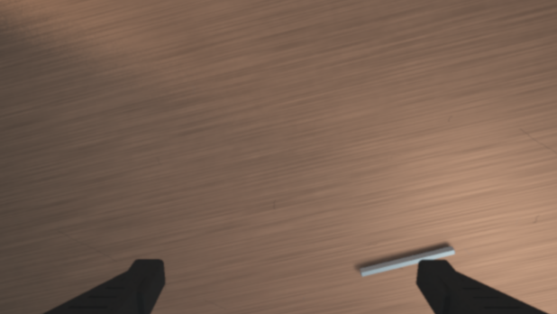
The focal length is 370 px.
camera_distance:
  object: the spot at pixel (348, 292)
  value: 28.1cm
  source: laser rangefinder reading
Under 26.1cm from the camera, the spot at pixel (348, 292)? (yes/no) no
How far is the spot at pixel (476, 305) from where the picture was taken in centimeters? It's 11.1cm away.
